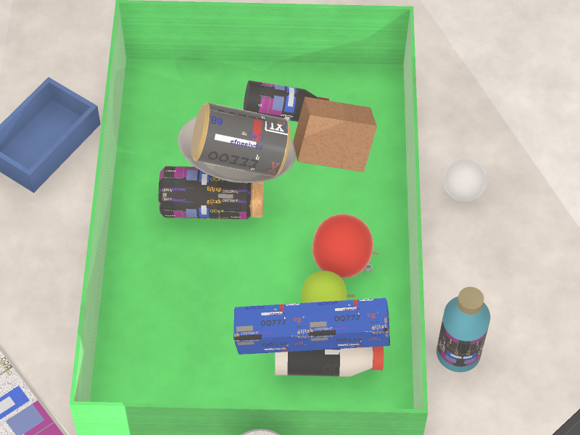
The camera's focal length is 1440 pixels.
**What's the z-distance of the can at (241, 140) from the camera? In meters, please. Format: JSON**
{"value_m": 1.75}

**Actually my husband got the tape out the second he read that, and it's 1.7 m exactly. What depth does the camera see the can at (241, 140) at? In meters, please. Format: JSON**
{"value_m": 1.7}

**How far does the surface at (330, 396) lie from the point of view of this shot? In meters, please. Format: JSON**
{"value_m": 1.69}

